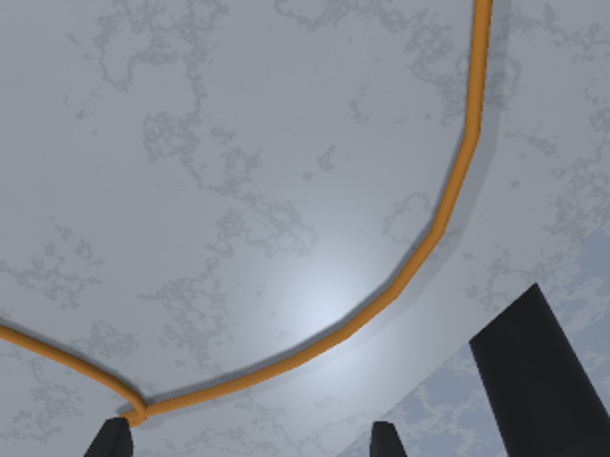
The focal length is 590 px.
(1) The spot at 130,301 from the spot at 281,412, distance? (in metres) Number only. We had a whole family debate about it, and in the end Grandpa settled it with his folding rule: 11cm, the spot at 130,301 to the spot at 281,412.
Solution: 0.11
